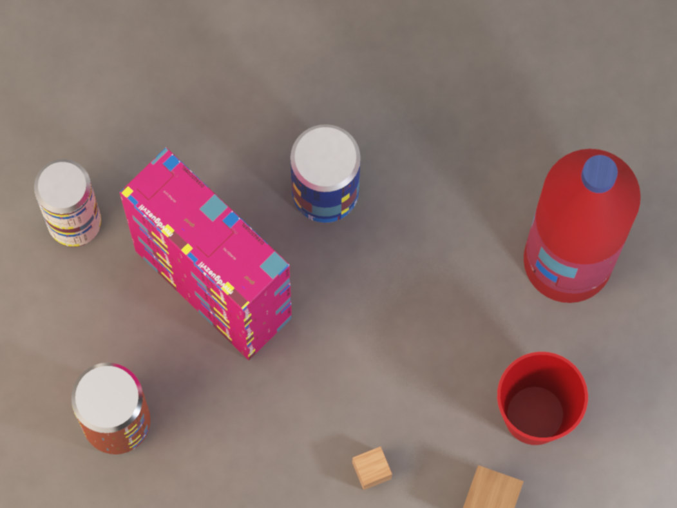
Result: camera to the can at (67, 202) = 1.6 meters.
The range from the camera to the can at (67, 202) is 1.6 meters.
